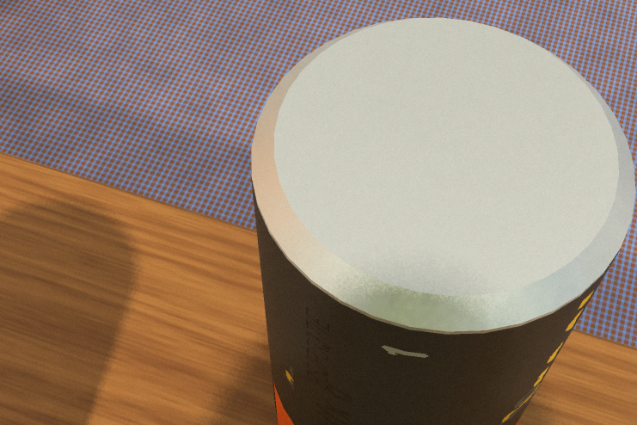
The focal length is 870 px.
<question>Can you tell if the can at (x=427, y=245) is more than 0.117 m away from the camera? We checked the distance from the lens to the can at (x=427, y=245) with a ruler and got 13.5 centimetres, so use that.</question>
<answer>yep</answer>
